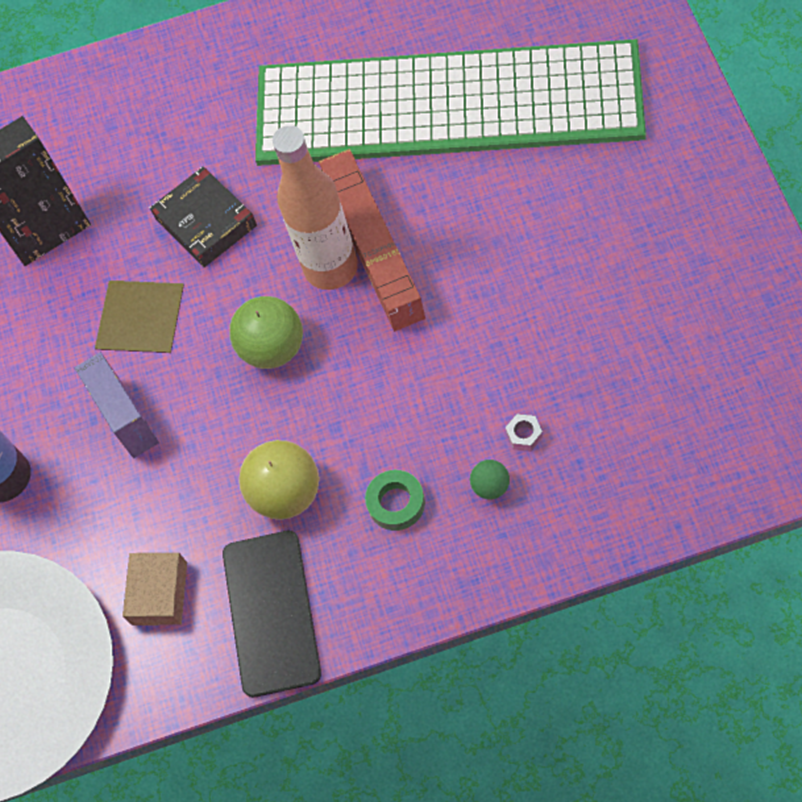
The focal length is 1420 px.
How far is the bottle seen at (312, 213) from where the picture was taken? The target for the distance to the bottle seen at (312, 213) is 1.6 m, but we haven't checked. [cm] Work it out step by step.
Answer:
True span ~ 5.7 cm
Edges: (283, 216), (338, 198)
Apparent span = sqrt((338 - 283)**2 + (216 - 198)**2) = 58 px
Distance from the camera = focal length * true span / apparent span = 1420 * 5.7 / 58 = 139.6 cm
